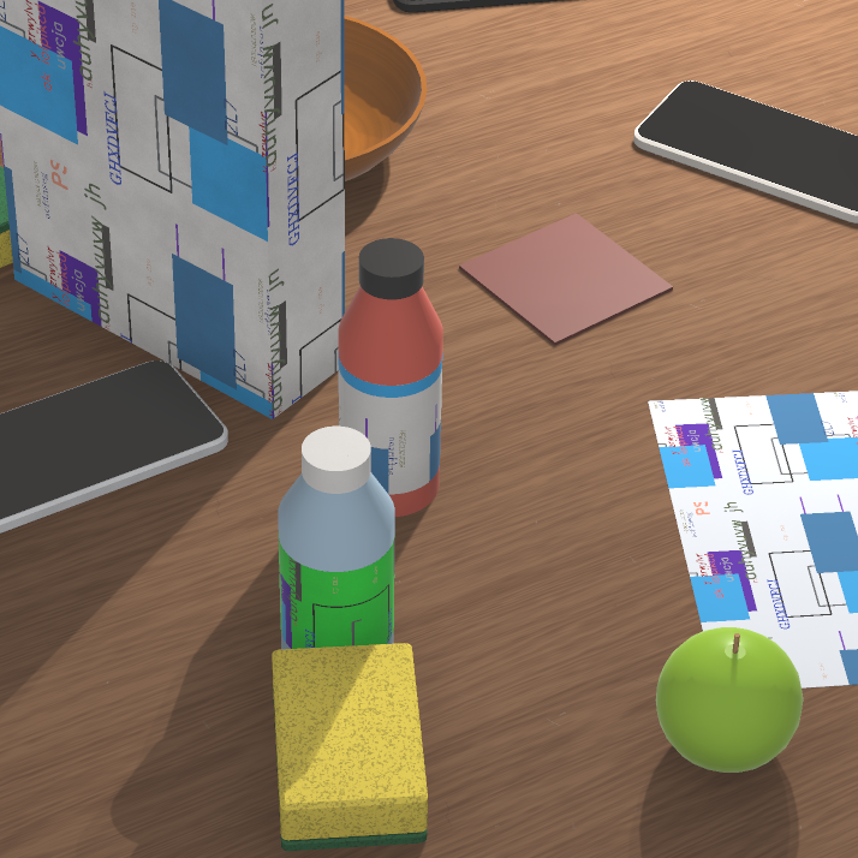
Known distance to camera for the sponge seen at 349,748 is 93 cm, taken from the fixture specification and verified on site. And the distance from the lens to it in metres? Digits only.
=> 0.93
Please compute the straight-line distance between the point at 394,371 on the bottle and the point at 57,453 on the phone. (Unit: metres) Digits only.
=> 0.14
